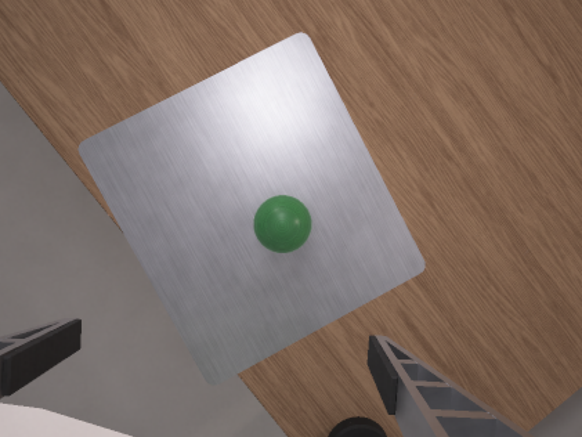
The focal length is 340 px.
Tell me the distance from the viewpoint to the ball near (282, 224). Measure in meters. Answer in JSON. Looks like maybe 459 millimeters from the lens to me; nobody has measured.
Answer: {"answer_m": 0.388}
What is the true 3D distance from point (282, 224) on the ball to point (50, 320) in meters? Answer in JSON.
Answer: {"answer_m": 1.286}
